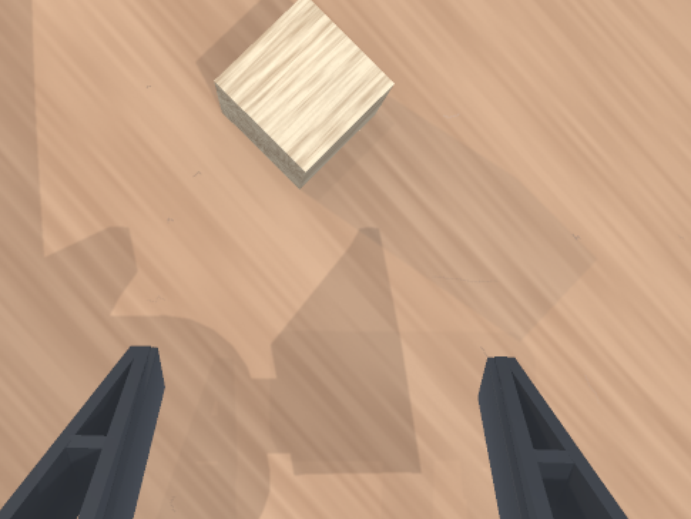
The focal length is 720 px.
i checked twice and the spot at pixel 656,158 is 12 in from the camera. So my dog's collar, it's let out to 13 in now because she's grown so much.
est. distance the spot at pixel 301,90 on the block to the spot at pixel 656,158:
6.2 in
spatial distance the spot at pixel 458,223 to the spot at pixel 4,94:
7.4 in
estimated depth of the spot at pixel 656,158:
12 in
